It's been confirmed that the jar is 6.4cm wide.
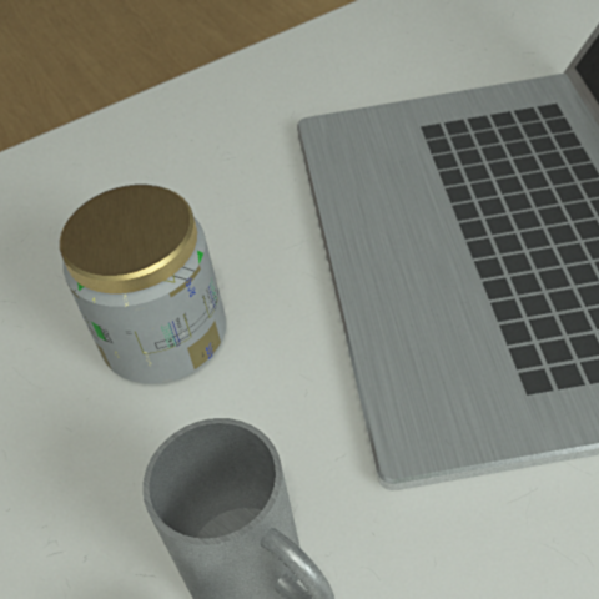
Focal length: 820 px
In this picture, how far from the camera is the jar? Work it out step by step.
True span = 6.4 cm, as given
Edges: (81, 313), (209, 253)
Span in pixels = √((209 − 81)² + (313 − 253)²) = 141 px
Distance from the camera = focal length × true span ÷ span in pixels = 820 × 6.4 ÷ 141 = 37.2 cm
